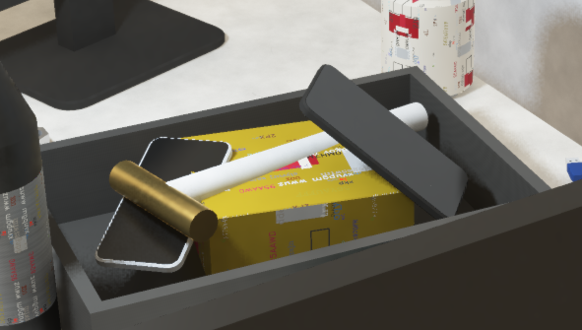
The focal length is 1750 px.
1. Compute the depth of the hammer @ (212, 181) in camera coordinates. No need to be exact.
The distance from the camera to the hammer @ (212, 181) is 1.4 m.
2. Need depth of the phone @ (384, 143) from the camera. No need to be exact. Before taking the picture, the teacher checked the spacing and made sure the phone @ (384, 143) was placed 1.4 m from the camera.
The camera sees the phone @ (384, 143) at a depth of 1.4 m.
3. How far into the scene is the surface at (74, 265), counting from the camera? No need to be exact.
The camera is separated from the surface at (74, 265) by 1.3 m.
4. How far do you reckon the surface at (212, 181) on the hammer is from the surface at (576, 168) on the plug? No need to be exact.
Going straight from the surface at (212, 181) on the hammer to the surface at (576, 168) on the plug covers 0.4 m.
